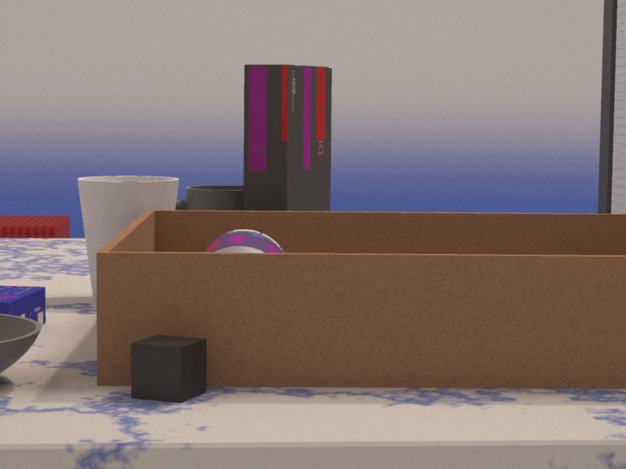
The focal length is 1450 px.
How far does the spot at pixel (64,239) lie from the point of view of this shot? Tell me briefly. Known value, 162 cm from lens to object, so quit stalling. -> Based on your figure, 162 cm.
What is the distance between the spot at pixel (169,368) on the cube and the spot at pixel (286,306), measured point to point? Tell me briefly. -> It comes to 7.9 cm.
